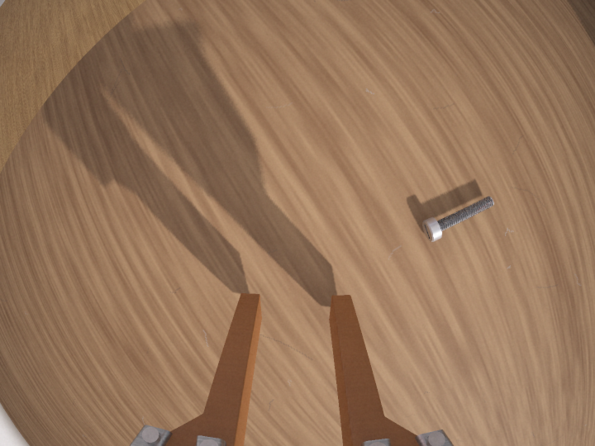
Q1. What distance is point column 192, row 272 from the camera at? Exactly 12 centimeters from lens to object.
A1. 12 centimeters

